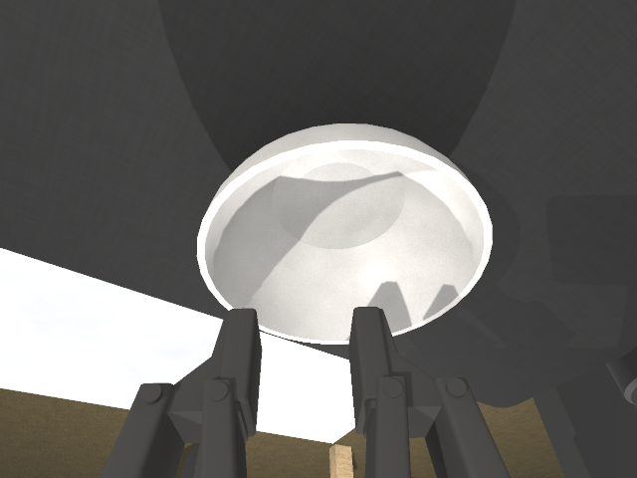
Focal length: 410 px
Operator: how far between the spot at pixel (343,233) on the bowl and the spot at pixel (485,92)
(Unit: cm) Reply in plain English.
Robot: Straight line: 9 centimeters.
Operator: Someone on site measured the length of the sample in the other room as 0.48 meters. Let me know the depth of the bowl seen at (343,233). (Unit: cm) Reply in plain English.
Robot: I'd say 21 centimeters.
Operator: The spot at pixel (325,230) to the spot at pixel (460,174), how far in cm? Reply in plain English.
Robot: Around 8.6 centimeters.
